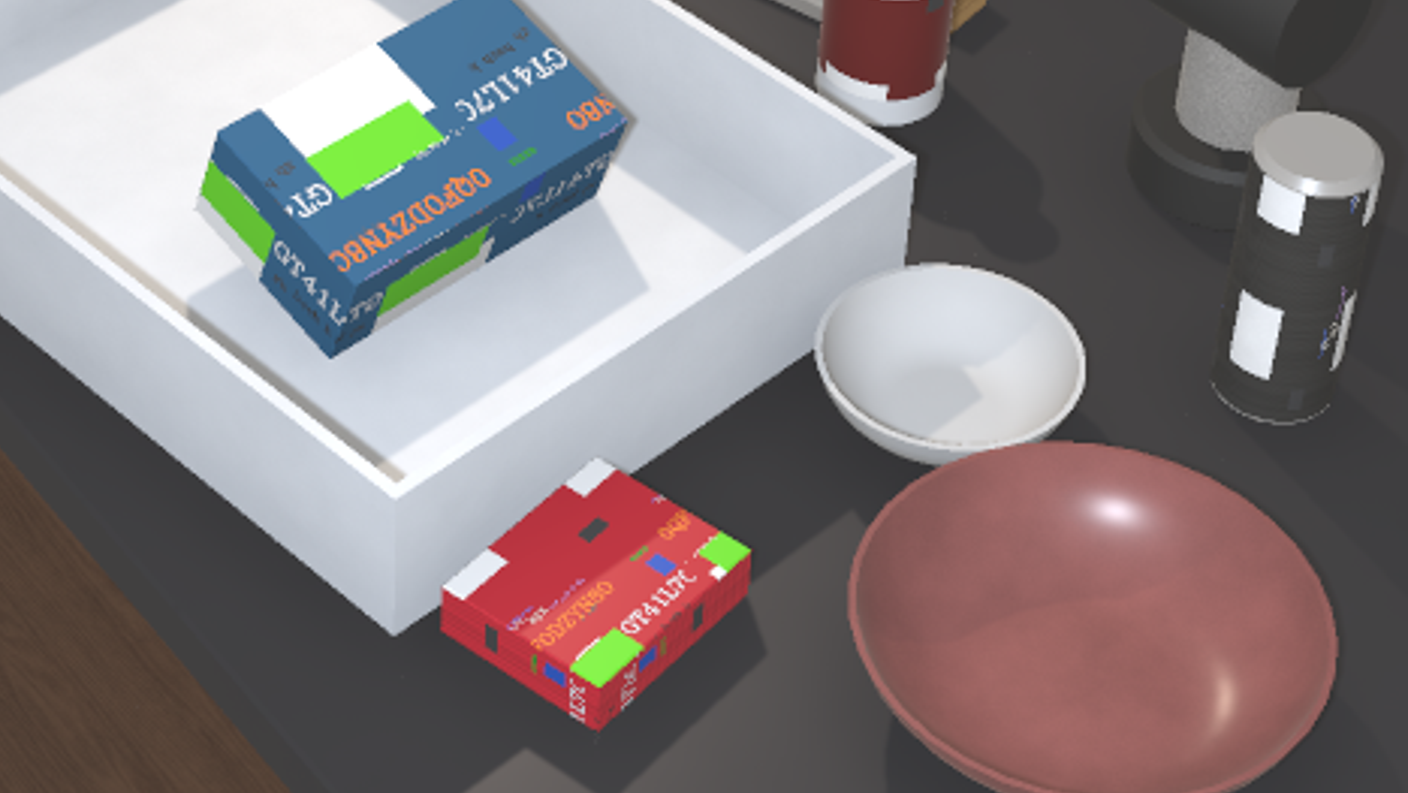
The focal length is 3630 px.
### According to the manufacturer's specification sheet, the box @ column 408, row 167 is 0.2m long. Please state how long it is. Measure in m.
0.2m

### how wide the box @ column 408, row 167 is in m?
0.13m

